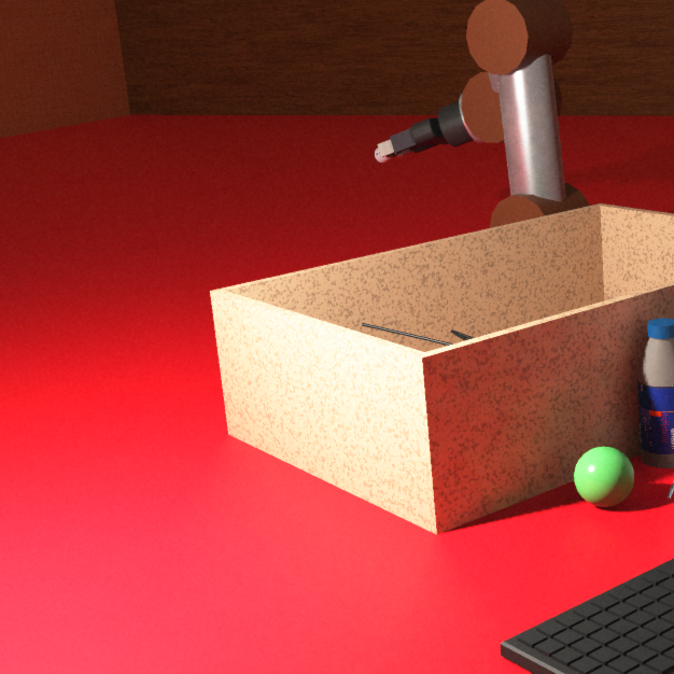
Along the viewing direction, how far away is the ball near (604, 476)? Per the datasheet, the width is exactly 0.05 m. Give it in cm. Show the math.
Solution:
Real span = 5.0 cm, as given
Edges: (574, 476), (633, 476)
Span in the image = 633 - 574 = 59 px
Focal length ≈ 1310 px
Distance = focal length · real span / span in the image = 1310 · 5.0 / 59 = 111.0 cm
